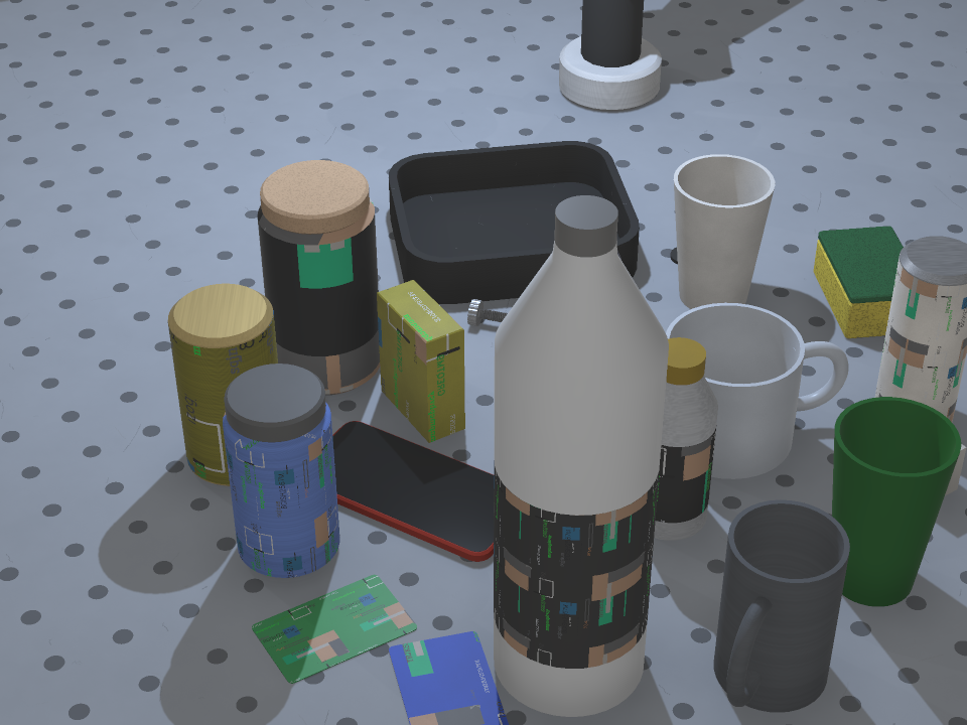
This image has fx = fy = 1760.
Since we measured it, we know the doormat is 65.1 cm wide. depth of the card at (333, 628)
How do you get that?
True size ≈ 8.5 cm
Opposite edges: (270, 655), (396, 600)
Apparent size = √((396 - 270)² + (655 - 600)²) = 137 px
Depth = focal length × true size / apparent size = 1760 × 8.5 / 137 = 109.2 cm
